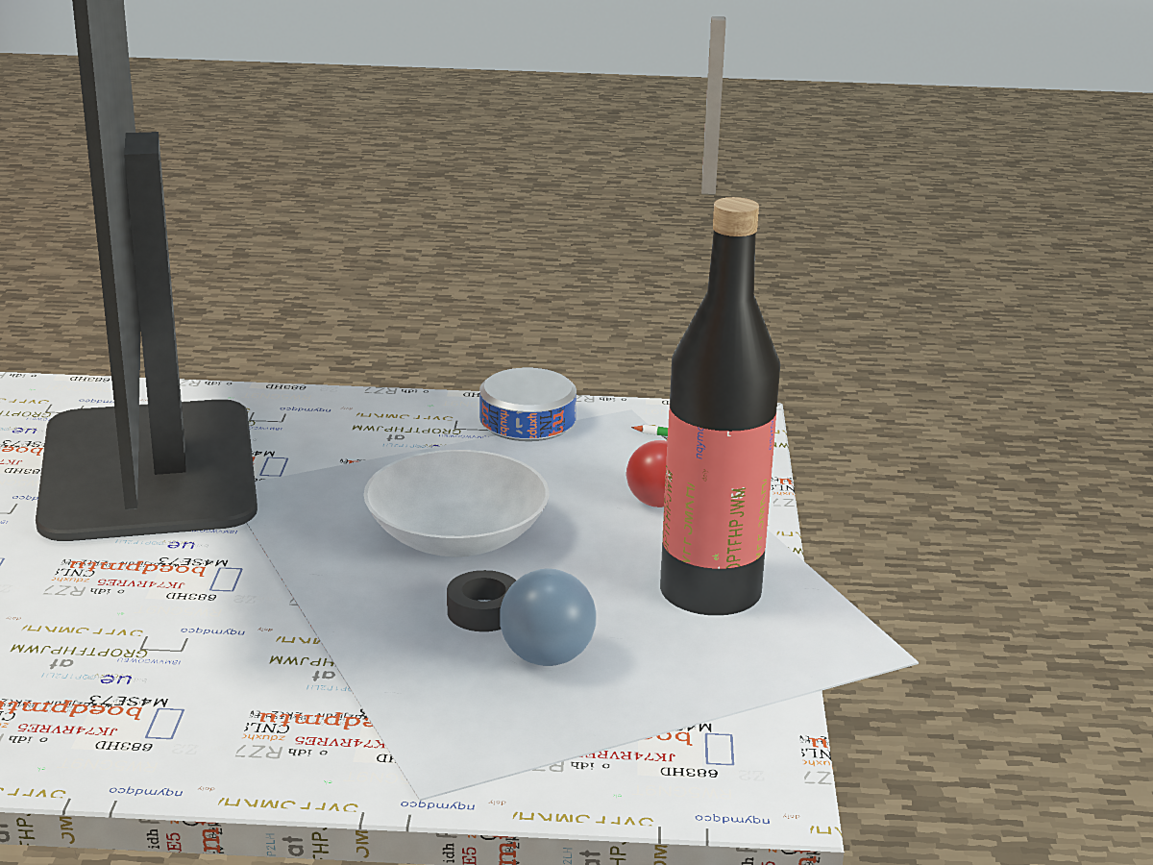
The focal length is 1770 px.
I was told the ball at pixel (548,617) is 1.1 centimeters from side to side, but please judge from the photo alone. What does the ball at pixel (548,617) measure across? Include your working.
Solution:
Depth ≈ 120.3 cm
Edges: (500, 617), (596, 617)
Size in pixels = 596 − 500 = 96 px
Actual size = depth × size in pixels / focal length = 120.3 × 96 / 1770 = 6.5 cm
